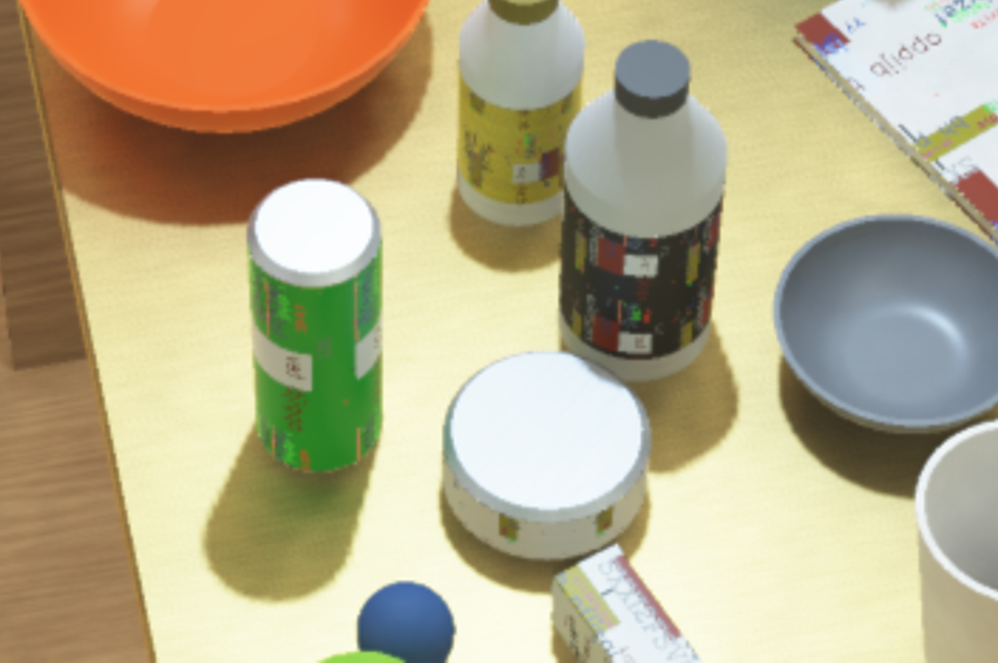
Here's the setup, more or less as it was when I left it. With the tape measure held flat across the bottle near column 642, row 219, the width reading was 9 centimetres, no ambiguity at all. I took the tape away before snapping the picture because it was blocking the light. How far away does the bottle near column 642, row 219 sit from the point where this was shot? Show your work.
Physical size = 9.0 cm (given)
Opposite edges: (563, 203), (721, 217)
Size in the image = √((721 - 563)² + (217 - 203)²) = 159 px
Focal length ≈ 3800 px
Distance = focal length × physical size / size in the image = 3800 × 9.0 / 159 = 215.1 cm
